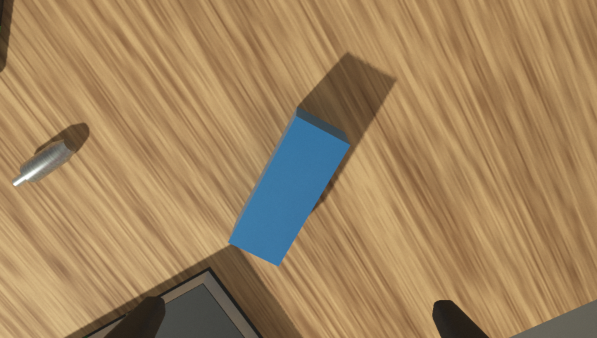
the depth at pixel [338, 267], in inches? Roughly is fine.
roughly 10 inches
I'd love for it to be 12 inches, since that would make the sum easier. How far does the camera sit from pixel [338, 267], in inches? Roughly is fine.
roughly 10 inches
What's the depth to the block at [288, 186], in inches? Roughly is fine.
roughly 8 inches
